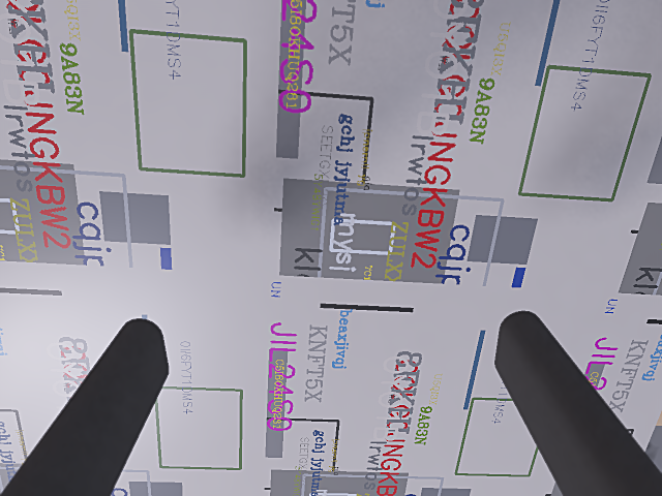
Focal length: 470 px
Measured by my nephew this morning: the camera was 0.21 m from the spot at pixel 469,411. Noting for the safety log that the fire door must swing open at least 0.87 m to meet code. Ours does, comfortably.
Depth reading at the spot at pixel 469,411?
0.21 m
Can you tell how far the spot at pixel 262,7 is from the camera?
0.15 m
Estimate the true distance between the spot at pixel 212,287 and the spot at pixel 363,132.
0.08 m
